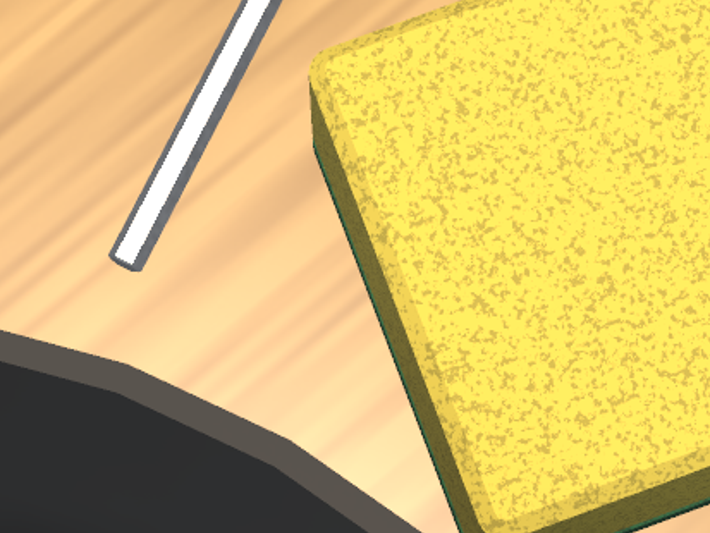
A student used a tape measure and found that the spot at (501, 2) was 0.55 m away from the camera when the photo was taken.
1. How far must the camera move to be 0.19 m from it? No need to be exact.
0.36 m
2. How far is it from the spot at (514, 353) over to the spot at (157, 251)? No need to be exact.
0.07 m
